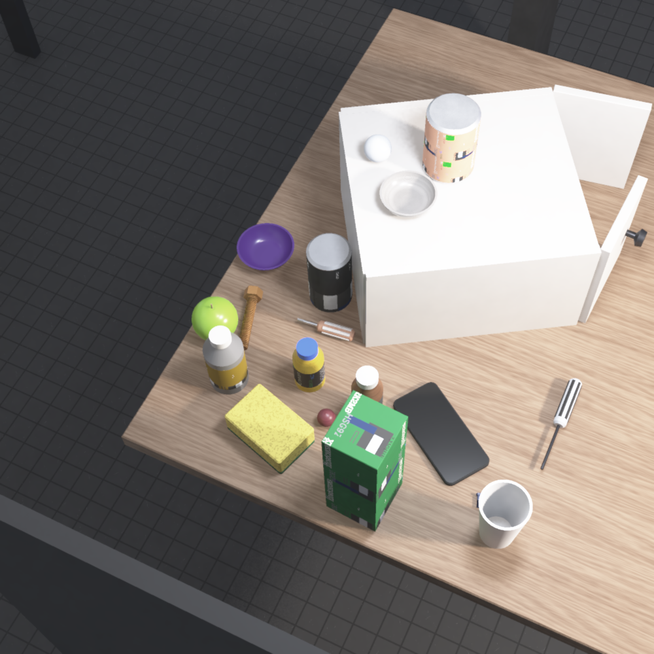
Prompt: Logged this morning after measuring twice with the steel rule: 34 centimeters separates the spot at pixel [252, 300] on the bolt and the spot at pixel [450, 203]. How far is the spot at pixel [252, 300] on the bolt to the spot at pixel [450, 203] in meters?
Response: It's 0.34 m, as stated.

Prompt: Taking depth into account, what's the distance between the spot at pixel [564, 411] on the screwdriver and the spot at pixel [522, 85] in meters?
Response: Straight line: 0.65 m.

